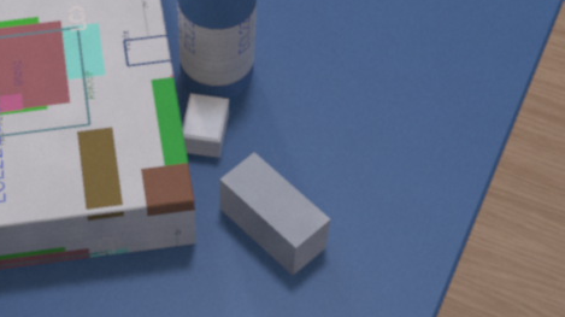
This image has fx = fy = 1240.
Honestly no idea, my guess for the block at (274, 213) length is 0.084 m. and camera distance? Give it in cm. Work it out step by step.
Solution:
Actual size ≈ 6.7 cm
Opposite edges: (230, 172), (318, 254)
Size in the image = √((318 - 230)² + (254 - 172)²) = 120 px
Depth = focal length · actual size / size in the image = 1240 · 6.7 / 120 = 69.2 cm
